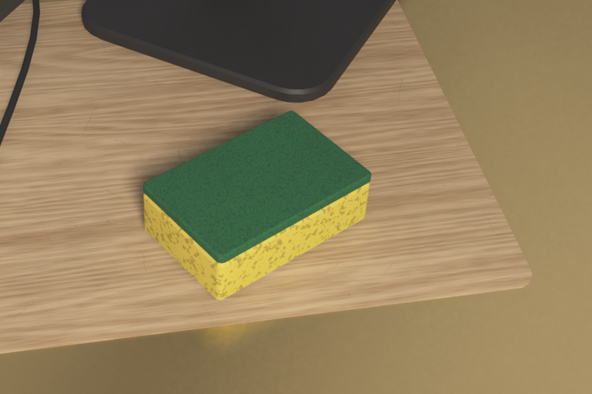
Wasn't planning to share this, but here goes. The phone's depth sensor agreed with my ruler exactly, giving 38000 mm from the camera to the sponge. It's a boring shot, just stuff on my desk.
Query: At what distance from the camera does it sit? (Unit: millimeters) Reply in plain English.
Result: Roughly 596 mm. The 38000 mm figure must have the wrong number or unit.
